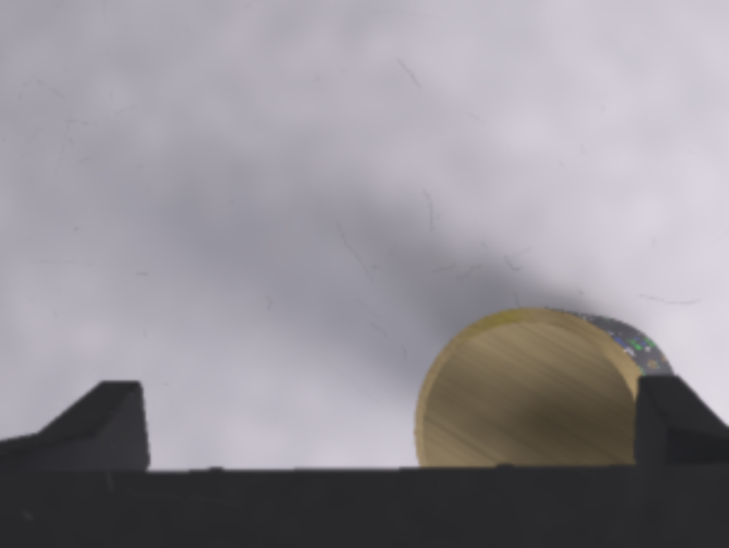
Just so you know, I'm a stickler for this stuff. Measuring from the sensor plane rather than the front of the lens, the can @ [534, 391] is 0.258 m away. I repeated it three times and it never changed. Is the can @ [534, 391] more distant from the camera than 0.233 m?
Yes.
